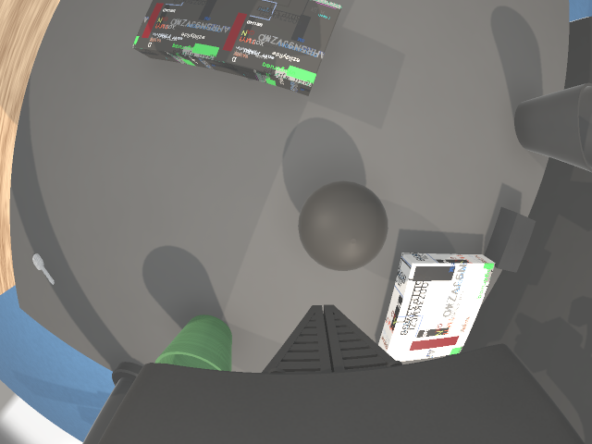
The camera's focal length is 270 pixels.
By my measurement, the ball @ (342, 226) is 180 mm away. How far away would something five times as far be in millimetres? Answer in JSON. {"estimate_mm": 900}
